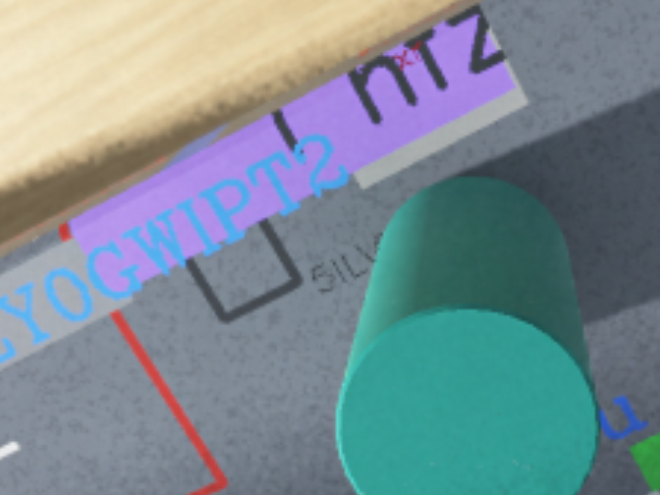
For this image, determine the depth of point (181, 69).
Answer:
I'd estimate 1144 millimeters.
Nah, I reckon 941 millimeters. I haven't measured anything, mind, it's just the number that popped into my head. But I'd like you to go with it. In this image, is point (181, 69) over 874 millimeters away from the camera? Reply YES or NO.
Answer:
YES.
